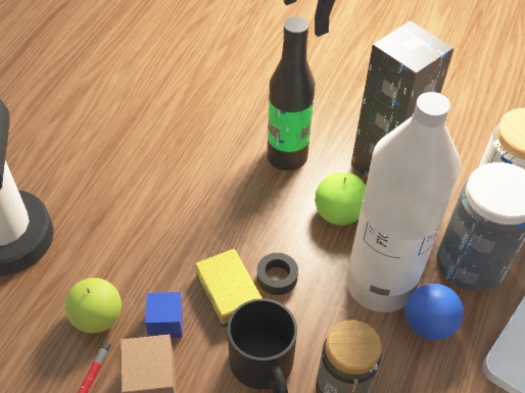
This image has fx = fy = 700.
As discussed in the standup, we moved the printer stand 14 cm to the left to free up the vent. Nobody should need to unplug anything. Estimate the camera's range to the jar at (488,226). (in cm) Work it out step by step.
Actual size ≈ 8.5 cm
Opposite edges: (453, 209), (522, 243)
Apparent size = √((522 − 453)² + (243 − 209)²) = 77 px
Distance from the camera = focal length × actual size / apparent size = 700 × 8.5 / 77 = 77.3 cm
